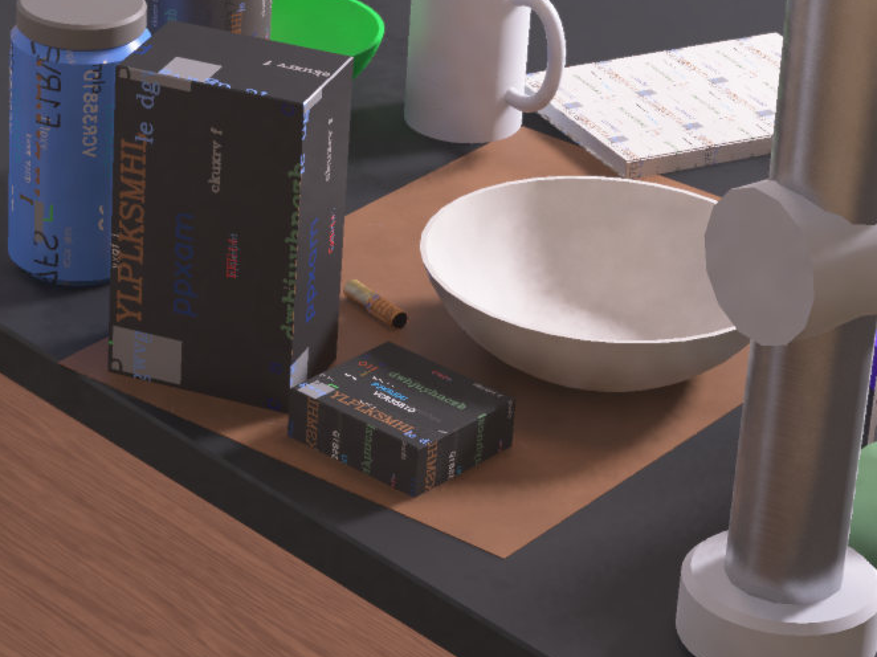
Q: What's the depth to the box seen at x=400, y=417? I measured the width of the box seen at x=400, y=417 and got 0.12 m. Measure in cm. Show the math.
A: Physical size = 12.0 cm (from the question)
Endpoints: (311, 377), (486, 458)
Size in the image = √((486 - 311)² + (458 - 377)²) = 193 px
Focal length ≈ 3580 px
Depth = focal length × physical size / size in the image = 3580 × 12.0 / 193 = 222.6 cm
